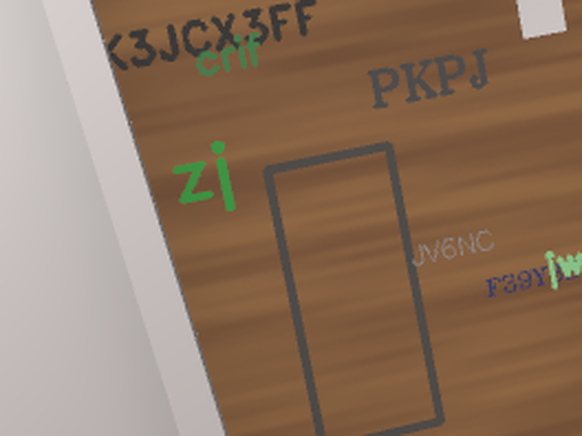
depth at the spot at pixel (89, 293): 20.4 centimeters
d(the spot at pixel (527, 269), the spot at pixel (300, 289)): 4.5 centimeters
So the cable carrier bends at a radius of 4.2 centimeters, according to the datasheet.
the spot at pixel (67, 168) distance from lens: 20.2 centimeters
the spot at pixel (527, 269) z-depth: 21.5 centimeters
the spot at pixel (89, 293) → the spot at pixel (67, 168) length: 2.3 centimeters
